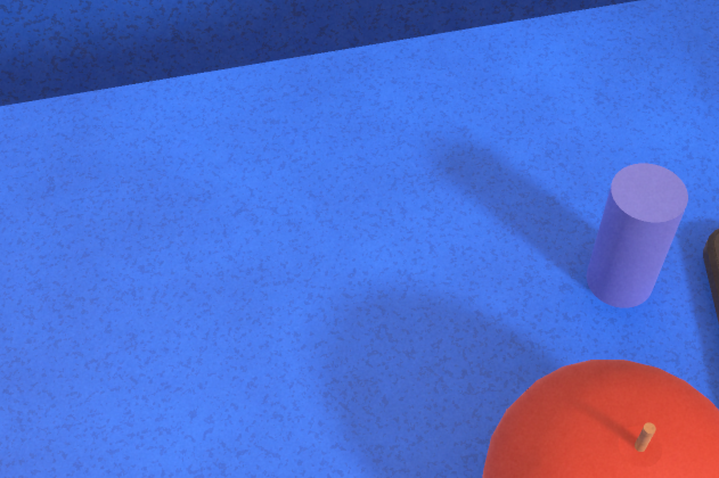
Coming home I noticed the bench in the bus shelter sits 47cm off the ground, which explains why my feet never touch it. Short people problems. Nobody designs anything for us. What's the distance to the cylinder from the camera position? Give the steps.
Real span ≈ 2.1 cm
Edges: (601, 222), (668, 249)
Span in the image = √((668 - 601)² + (249 - 222)²) = 72 px
Focal length ≈ 860 px
Depth = focal length × real span / span in the image = 860 × 2.1 / 72 = 25.1 cm
